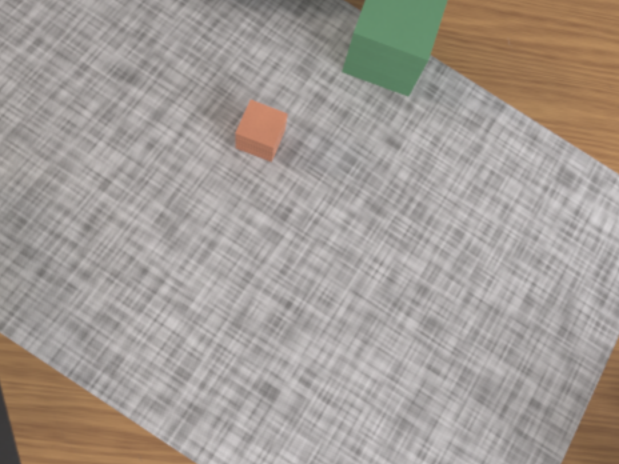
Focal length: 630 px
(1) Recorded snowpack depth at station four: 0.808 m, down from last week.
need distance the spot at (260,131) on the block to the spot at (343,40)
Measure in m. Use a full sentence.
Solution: The straight-line distance between the spot at (260,131) on the block and the spot at (343,40) is 0.085 m.
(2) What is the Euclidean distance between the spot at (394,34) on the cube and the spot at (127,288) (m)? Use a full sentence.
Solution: The Euclidean distance from the spot at (394,34) on the cube to the spot at (127,288) measures 0.184 m.
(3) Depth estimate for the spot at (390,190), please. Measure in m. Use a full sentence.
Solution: The distance from the camera to the spot at (390,190) is 0.34 m.
